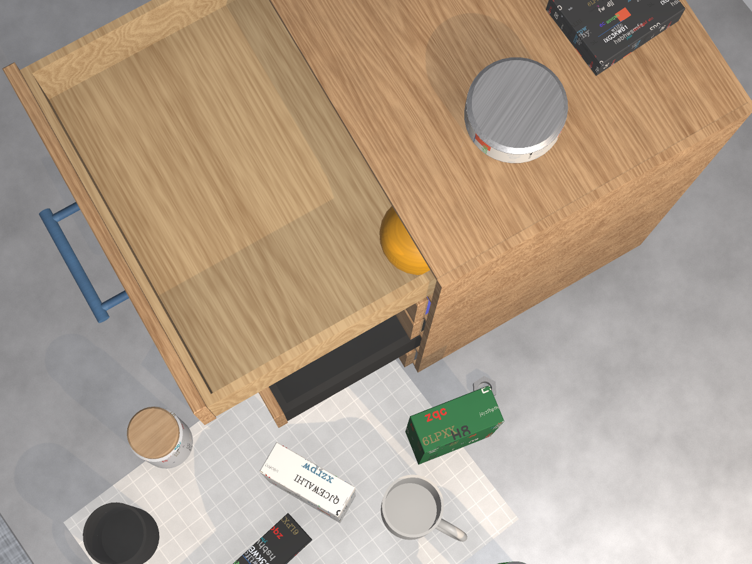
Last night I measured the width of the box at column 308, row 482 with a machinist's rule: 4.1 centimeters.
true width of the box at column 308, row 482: 4.1 centimeters
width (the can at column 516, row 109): 8.6 centimeters
